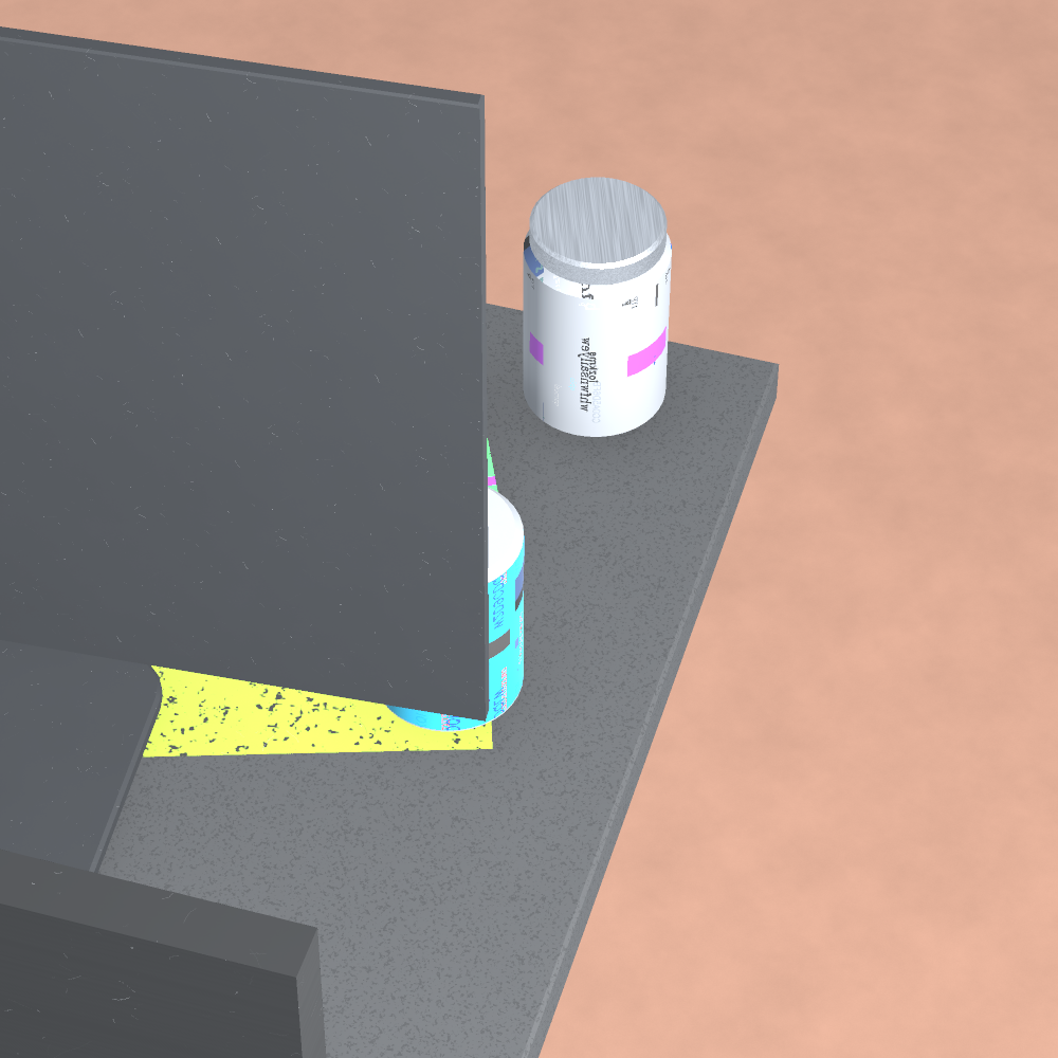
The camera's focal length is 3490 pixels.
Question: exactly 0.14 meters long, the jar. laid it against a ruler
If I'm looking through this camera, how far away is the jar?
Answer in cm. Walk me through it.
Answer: True size ~ 14.0 cm (given)
Edge pixels: (595, 436), (598, 178)
Size in the image = sqrt((598 - 595)**2 + (436 - 178)**2) = 258 px
Depth = focal length * true size / size in the image = 3490 * 14.0 / 258 = 189.4 cm
